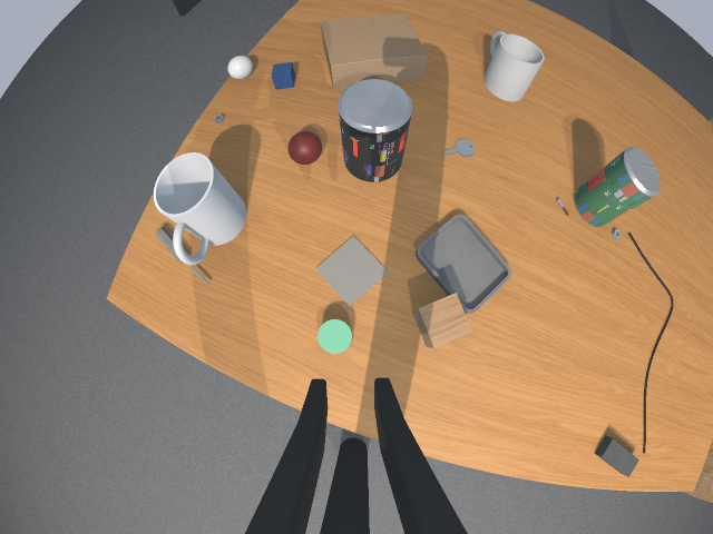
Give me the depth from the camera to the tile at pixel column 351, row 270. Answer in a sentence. The tile at pixel column 351, row 270 sits about 14.1 inches away.
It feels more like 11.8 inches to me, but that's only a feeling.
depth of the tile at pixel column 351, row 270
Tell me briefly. Estimated at 14.1 inches.
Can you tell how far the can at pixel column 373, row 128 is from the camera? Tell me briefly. It's about 10.9 inches away.
